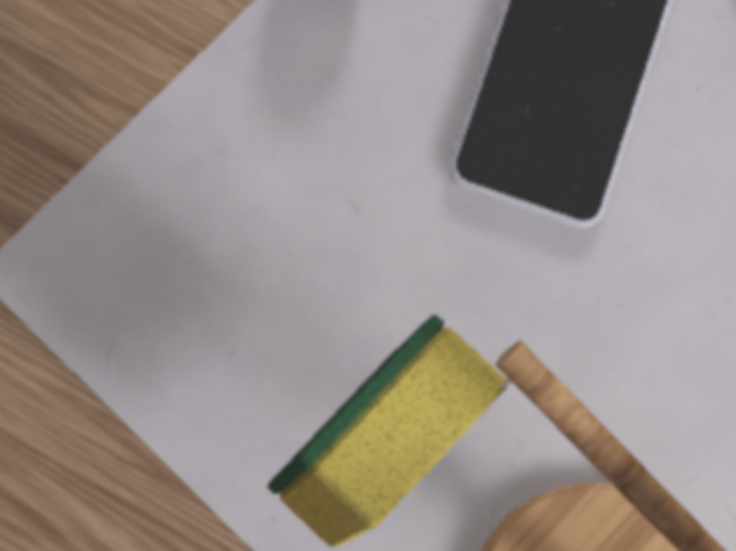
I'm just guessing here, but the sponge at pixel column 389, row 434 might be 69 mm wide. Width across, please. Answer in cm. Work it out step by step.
Depth ≈ 86.7 cm
Opposite edges: (350, 399), (427, 472)
Size in pixels = √((427 - 350)² + (472 - 399)²) = 106 px
Focal length ≈ 2470 px
Physical size = depth · size in pixels / focal length = 86.7 · 106 / 2470 = 3.7 cm
